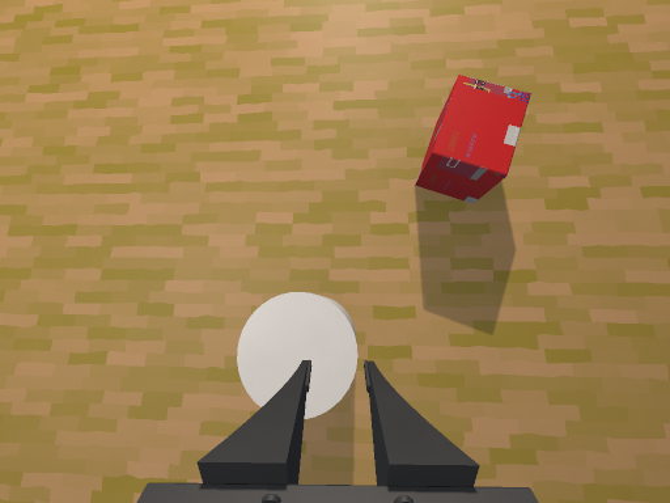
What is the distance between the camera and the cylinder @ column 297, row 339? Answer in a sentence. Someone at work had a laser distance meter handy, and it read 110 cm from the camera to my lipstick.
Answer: The cylinder @ column 297, row 339 sits 14.6 cm from the camera.
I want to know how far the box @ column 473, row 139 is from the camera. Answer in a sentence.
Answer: The box @ column 473, row 139 has a depth from the camera of 18.4 cm.
